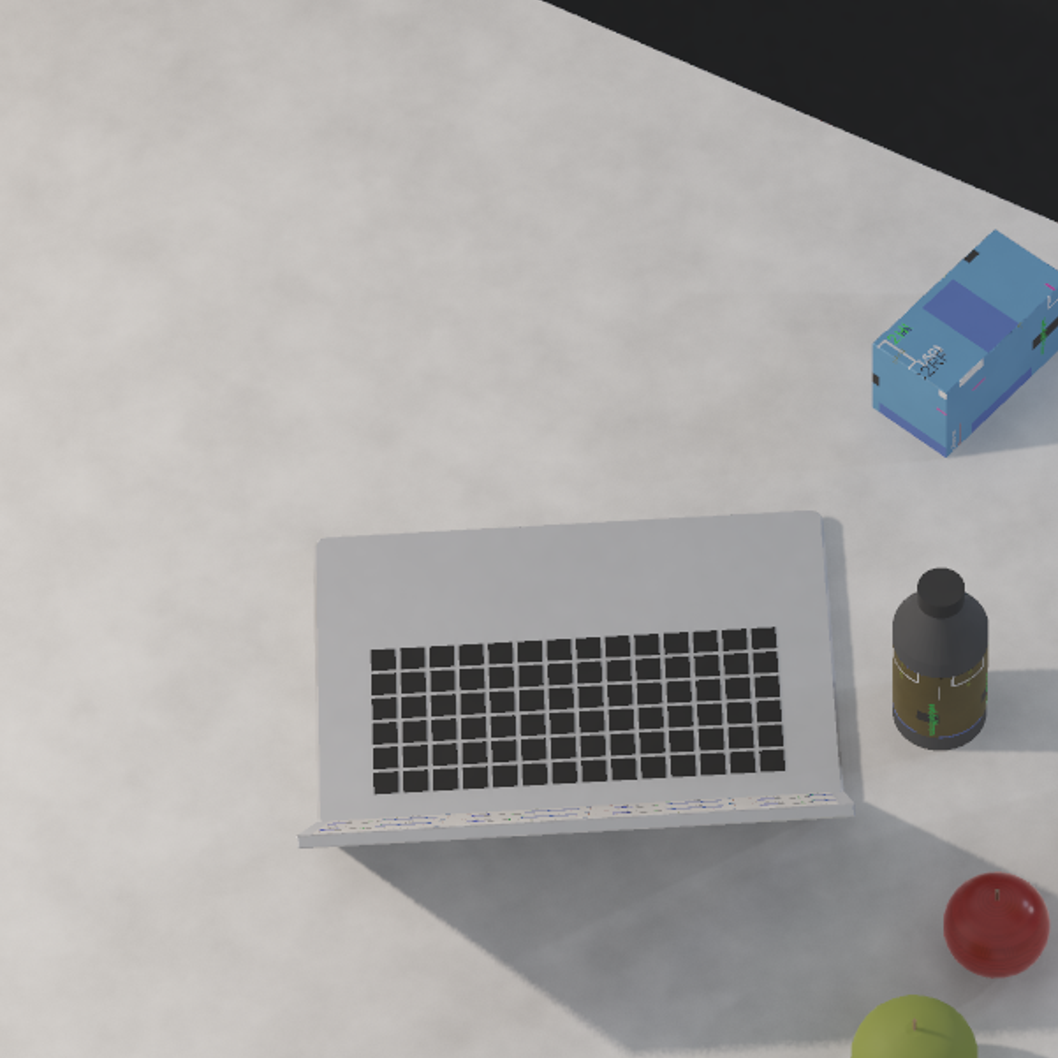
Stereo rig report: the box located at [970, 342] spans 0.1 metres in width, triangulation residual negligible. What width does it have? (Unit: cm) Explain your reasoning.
Actual size ≈ 10.0 cm, as given
Answer: 10.0 cm
